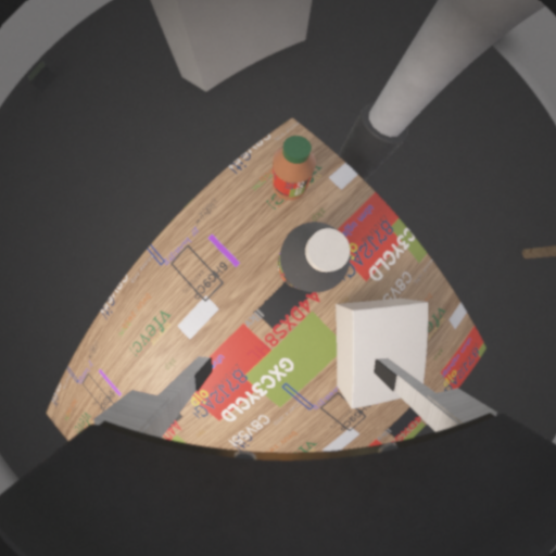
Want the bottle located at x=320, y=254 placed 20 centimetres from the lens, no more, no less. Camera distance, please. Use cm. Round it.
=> 16
